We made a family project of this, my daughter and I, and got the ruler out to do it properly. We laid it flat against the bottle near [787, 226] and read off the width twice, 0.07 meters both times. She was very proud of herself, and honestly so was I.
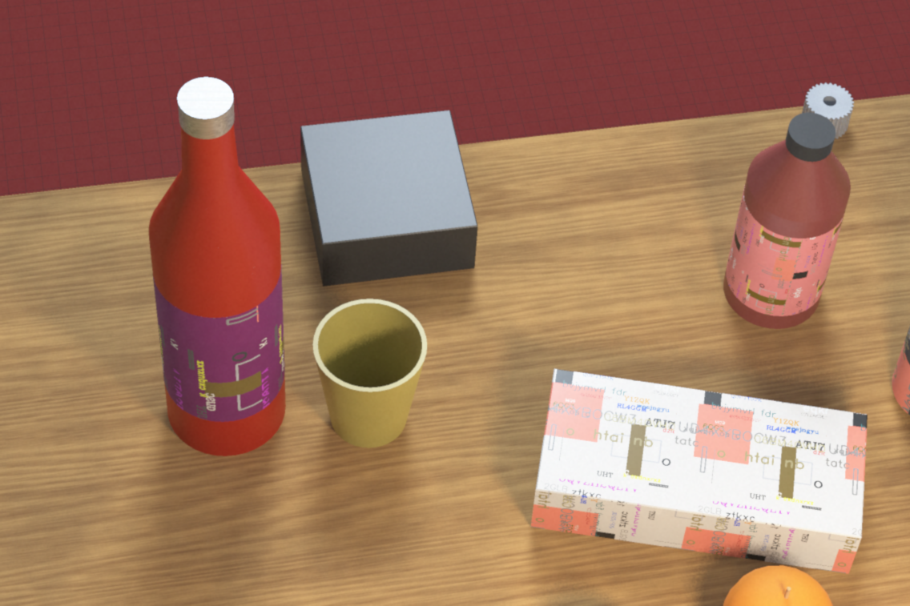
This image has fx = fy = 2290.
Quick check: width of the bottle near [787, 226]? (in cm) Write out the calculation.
True span ≈ 7.0 cm (as stated)
Answer: 7.0 cm
